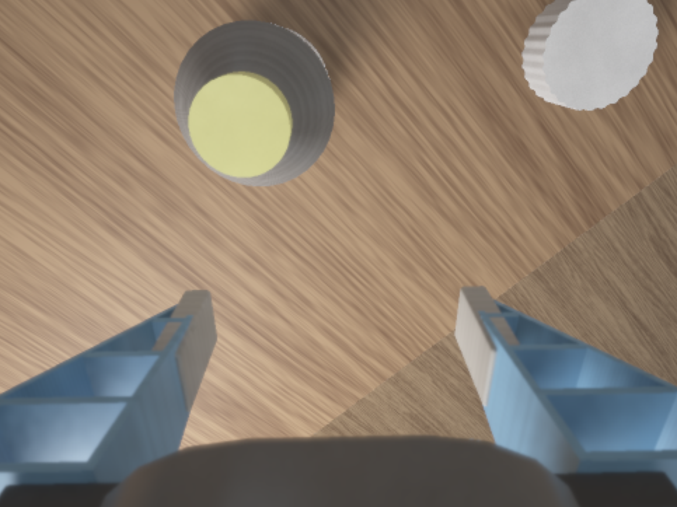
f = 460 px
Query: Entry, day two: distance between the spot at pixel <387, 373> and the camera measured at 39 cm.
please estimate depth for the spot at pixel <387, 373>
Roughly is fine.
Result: 39 cm.
